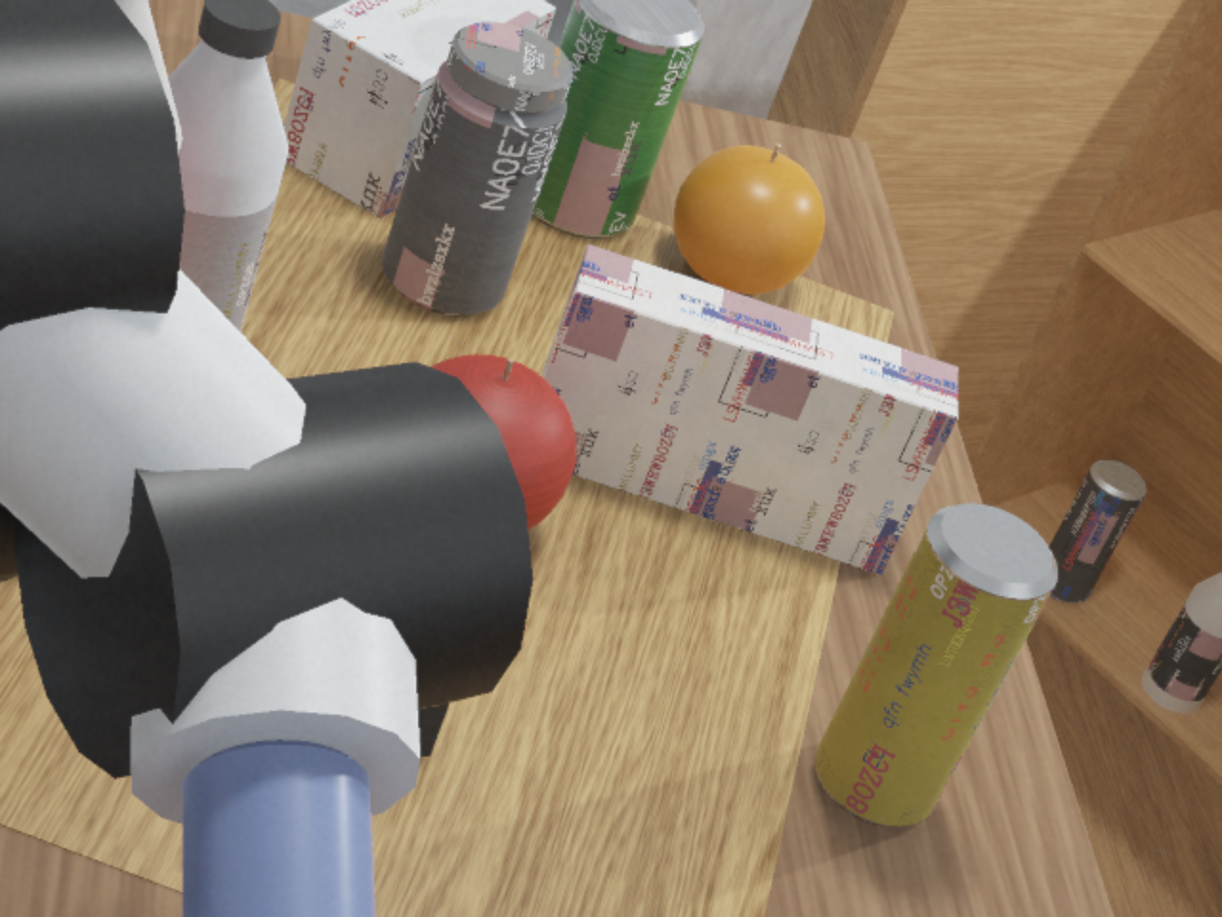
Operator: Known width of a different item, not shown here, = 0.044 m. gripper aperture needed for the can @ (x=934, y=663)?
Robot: about 0.052 m
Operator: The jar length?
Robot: about 0.139 m
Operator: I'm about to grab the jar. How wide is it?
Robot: about 0.061 m
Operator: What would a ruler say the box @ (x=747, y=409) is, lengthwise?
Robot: about 0.176 m
